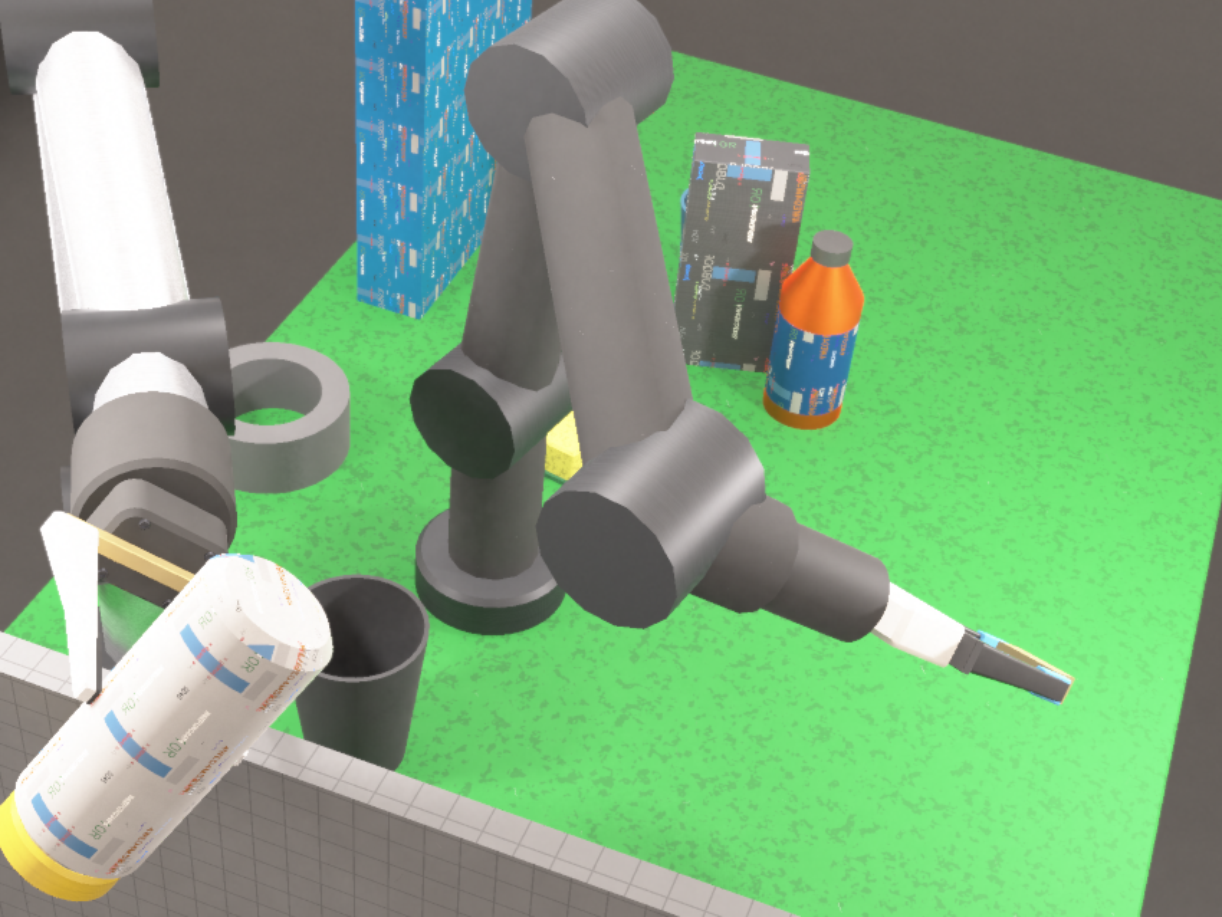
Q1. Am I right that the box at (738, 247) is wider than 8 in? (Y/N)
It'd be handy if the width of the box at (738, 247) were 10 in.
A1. N

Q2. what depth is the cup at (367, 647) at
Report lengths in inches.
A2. 46.1

